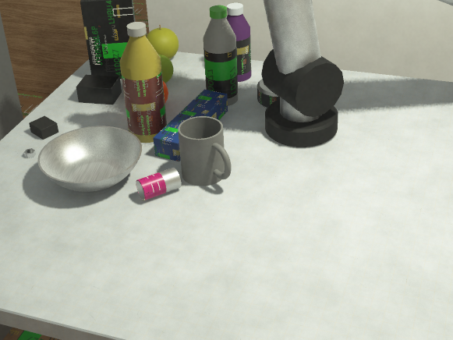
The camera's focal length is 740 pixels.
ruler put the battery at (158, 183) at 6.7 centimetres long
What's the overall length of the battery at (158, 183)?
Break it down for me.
Physical size = 6.7 cm, as given
So the length is 6.7 cm.
